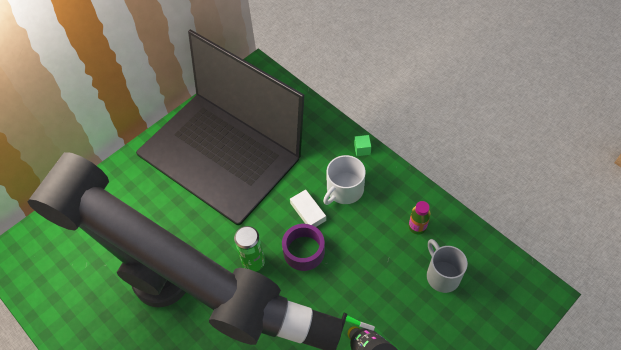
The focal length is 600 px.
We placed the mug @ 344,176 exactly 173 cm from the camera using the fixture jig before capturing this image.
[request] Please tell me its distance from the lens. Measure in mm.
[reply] 1730 mm
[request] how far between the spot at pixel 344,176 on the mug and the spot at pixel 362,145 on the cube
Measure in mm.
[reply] 105 mm
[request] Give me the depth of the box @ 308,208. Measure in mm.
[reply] 1652 mm
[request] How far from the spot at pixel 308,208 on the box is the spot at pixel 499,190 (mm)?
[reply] 1434 mm
